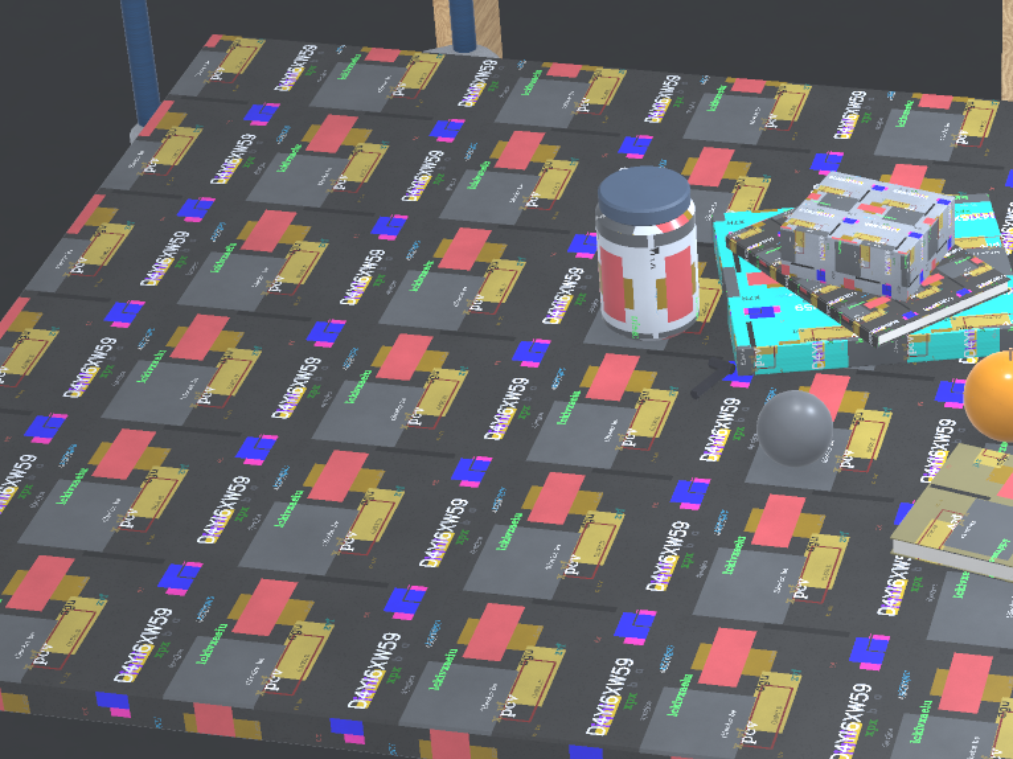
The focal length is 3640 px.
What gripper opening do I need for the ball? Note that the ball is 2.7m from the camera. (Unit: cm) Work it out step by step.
Depth = 270.0 cm, as given
Opposite edges: (757, 428), (832, 428)
Size in the image = 832 - 757 = 75 px
True size = depth * size in the image / focal length = 270.0 * 75 / 3640 = 5.6 cm
